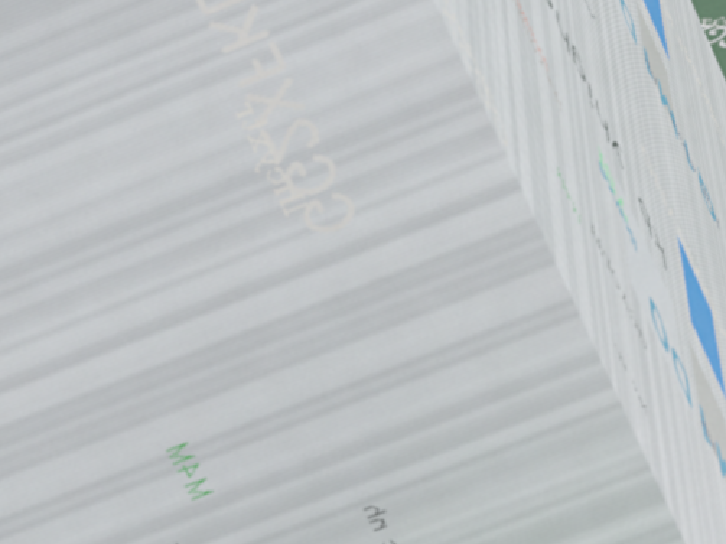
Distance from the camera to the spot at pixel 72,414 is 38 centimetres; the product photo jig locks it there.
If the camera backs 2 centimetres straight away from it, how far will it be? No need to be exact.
It works out to 40 centimetres.

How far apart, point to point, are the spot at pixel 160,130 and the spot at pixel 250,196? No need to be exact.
I get 1 centimetre.

